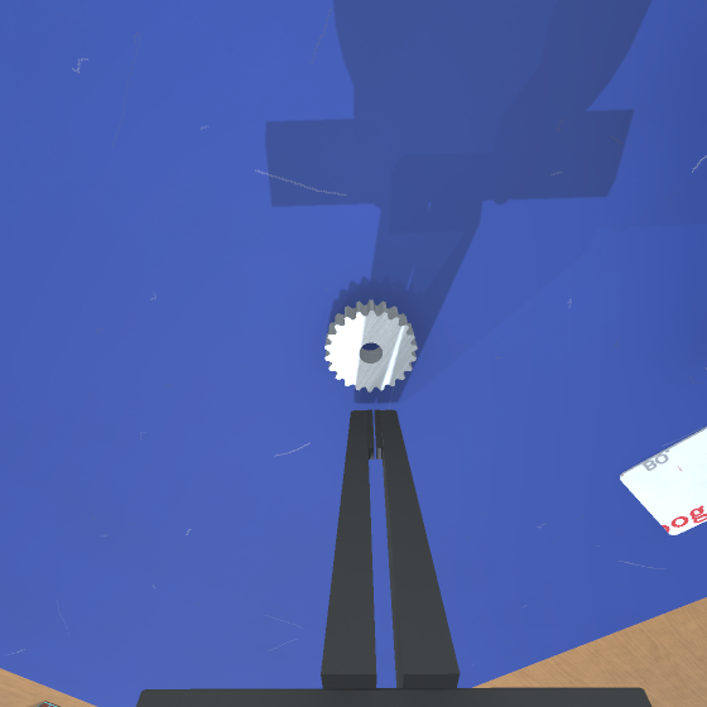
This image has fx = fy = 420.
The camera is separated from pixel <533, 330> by 15 centimeters.
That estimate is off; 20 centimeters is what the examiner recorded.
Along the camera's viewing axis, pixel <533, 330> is 20 centimeters out.
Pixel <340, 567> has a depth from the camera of 13 centimeters.
